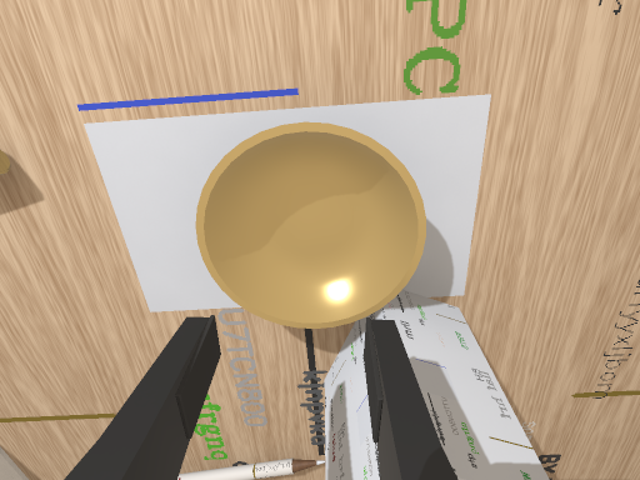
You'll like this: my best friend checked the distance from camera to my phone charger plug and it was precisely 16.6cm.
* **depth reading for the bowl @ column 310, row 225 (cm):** 15.7
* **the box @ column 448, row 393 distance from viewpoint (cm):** 12.5
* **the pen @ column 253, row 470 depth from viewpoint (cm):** 23.4
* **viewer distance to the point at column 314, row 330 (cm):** 18.9
